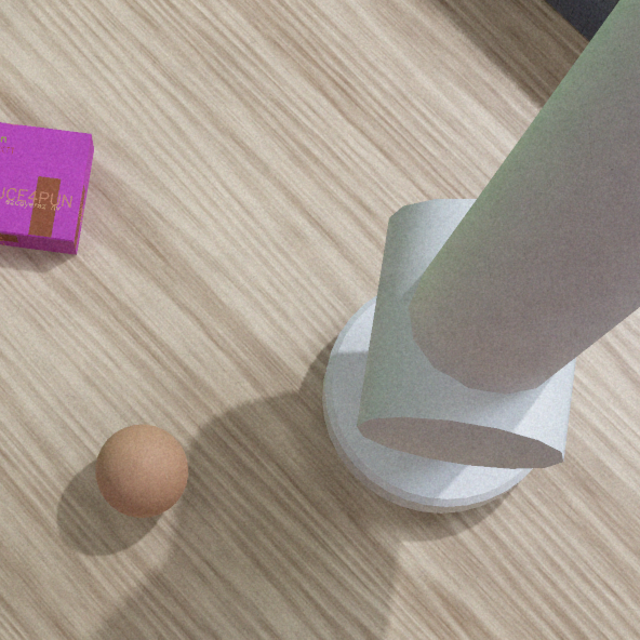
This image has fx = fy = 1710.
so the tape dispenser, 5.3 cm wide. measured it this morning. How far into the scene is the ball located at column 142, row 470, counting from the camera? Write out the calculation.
Actual span: about 5.5 cm
Endpoints: (95, 470), (187, 470)
Apparent span = 187 - 95 = 92 px
Depth = focal length * actual span / apparent span = 1710 * 5.5 / 92 = 102.2 cm
